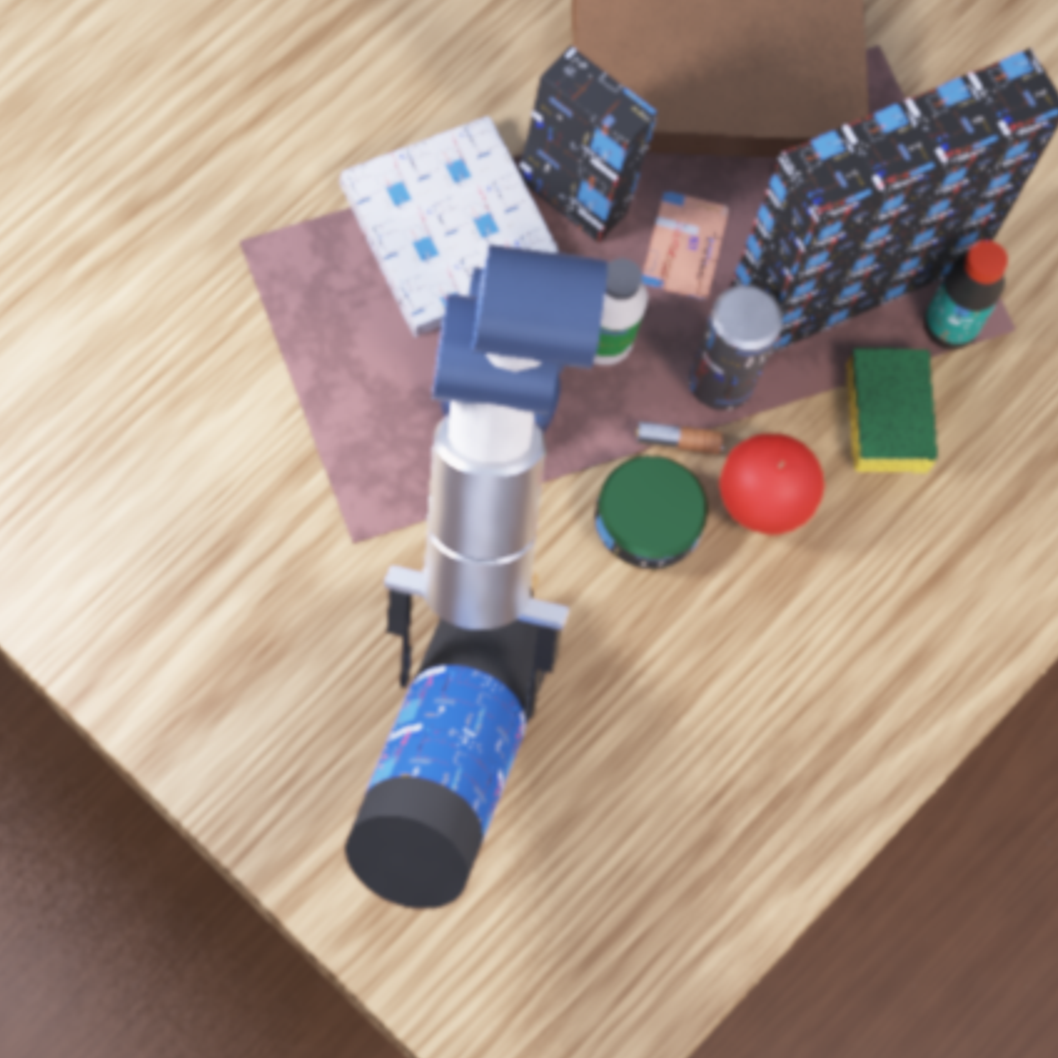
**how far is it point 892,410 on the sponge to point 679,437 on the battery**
0.17 meters

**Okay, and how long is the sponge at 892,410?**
0.1 meters

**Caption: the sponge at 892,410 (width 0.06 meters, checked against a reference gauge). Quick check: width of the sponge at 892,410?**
0.06 meters

